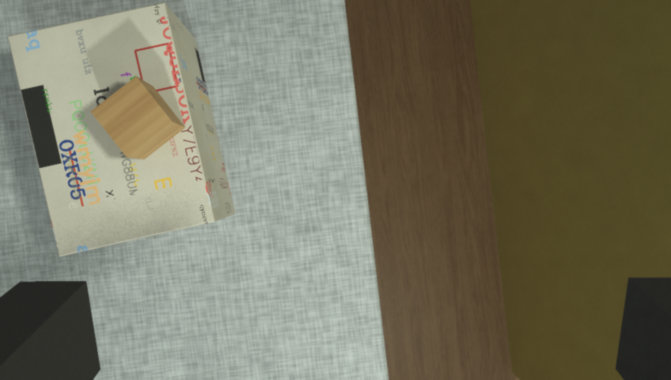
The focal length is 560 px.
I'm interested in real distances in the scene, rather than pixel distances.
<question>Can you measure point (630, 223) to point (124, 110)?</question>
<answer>25.4 inches</answer>
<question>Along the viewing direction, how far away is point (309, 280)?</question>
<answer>17.2 inches</answer>
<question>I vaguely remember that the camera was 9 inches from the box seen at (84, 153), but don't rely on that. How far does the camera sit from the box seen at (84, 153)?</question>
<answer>13.5 inches</answer>
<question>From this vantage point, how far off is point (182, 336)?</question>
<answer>17.1 inches</answer>
